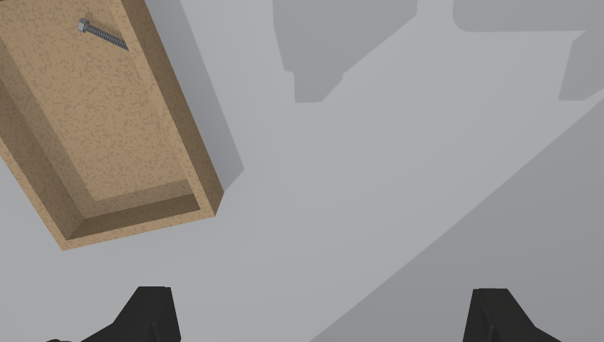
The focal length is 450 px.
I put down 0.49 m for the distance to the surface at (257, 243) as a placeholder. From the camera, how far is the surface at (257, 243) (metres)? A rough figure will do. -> It's about 0.22 m away.
